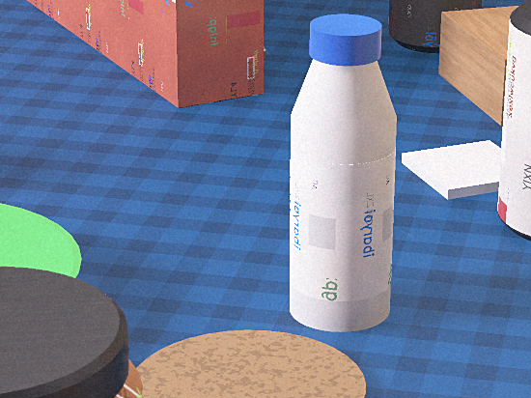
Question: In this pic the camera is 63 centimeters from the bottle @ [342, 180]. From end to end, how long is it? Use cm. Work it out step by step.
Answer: Distance from the camera: about 63.0 cm, as given
Edge pixels: (340, 331), (345, 15)
Apparent span = sqrt((345 - 340)^2 + (331 - 15)^2) = 316 px
Focal length: about 1680 px
Real span = distance from the camera * apparent span / focal length = 63.0 * 316 / 1680 = 11.8 cm
